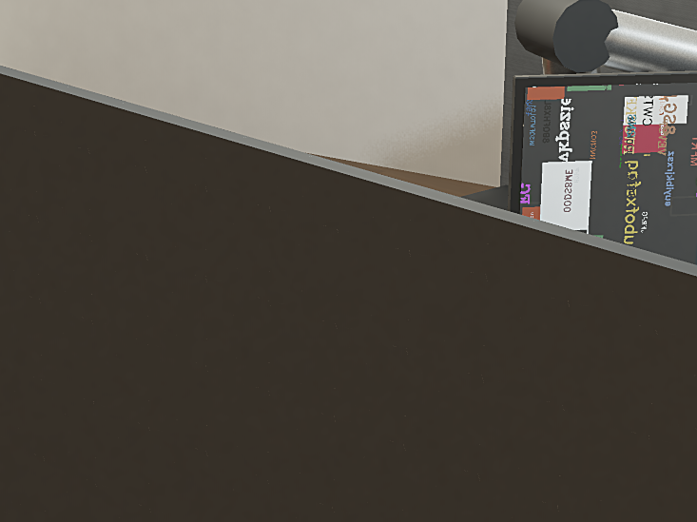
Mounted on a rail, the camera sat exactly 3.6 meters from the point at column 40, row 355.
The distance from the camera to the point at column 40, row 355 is 3.6 meters.
